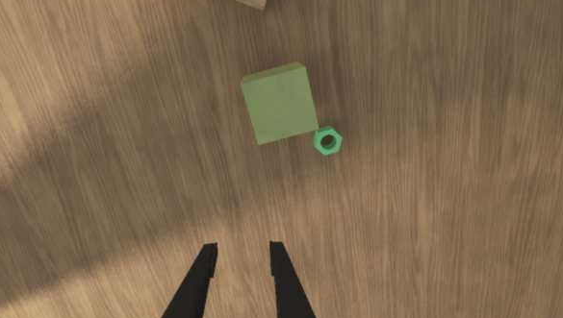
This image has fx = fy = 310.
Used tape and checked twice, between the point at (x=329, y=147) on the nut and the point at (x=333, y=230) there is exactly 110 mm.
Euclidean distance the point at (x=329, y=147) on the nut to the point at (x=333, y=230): 110 mm
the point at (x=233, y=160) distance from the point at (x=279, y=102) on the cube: 105 mm
